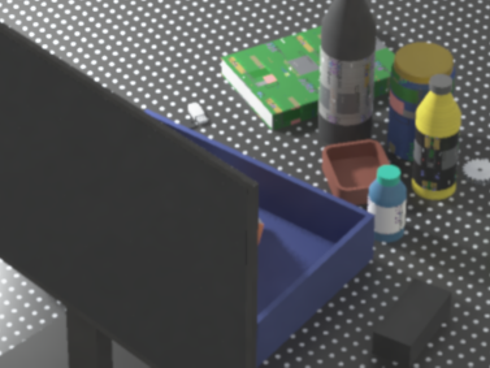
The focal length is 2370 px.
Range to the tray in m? approx. 3.28 m
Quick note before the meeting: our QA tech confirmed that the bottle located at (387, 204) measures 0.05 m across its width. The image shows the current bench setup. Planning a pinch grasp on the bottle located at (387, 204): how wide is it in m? 0.05 m
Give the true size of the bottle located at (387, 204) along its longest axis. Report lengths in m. approx. 0.11 m
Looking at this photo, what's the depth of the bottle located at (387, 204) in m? approx. 3.25 m
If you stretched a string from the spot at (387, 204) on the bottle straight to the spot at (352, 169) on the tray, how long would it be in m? approx. 0.17 m
